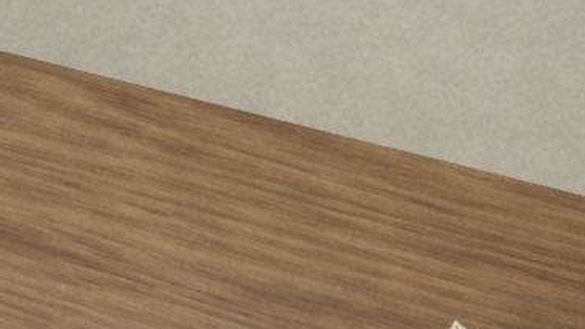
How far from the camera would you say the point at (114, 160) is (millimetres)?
Approx. 345 millimetres.

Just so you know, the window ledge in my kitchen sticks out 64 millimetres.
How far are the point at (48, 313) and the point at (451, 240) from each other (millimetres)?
Approx. 218 millimetres.

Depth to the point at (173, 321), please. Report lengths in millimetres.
Approx. 287 millimetres.

